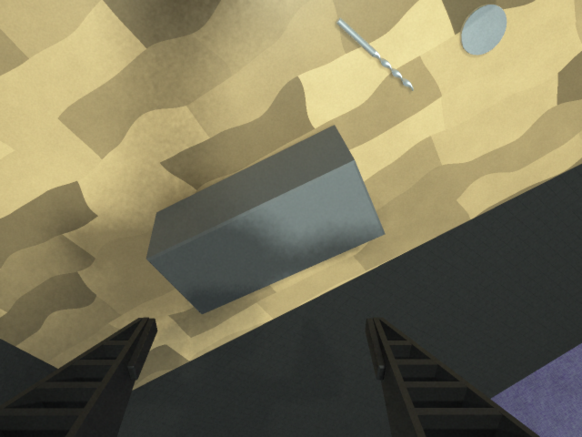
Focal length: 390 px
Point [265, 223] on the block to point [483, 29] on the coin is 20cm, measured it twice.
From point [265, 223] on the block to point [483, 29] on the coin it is 20cm.
